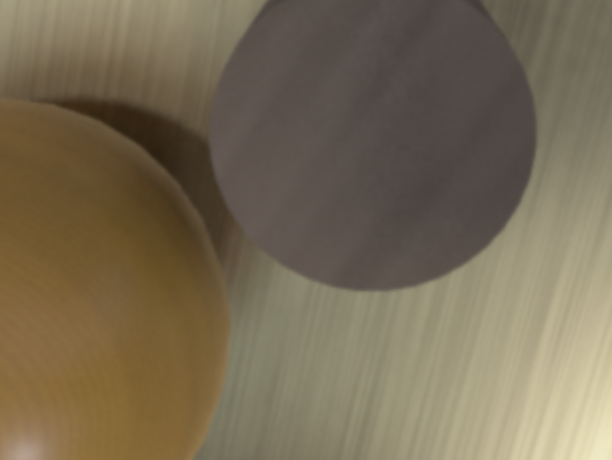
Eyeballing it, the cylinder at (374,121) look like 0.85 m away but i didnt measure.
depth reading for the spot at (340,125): 0.119 m
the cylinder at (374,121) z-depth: 0.119 m
